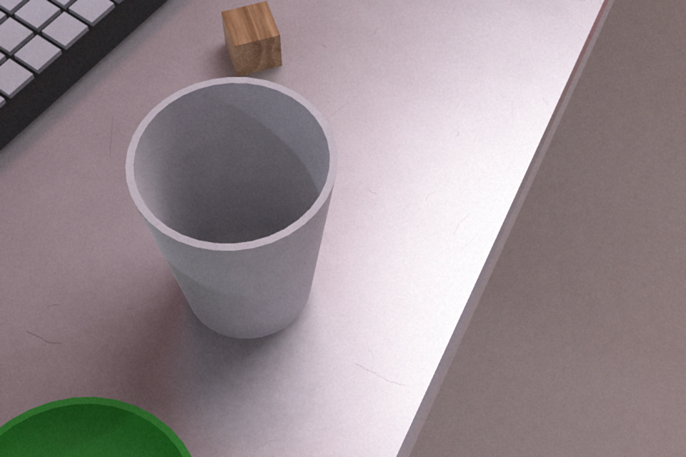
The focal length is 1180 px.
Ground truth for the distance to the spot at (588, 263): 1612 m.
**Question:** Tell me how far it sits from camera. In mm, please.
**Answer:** It looks closer to 1612 millimeters, so I'd double-check that 1612 m.

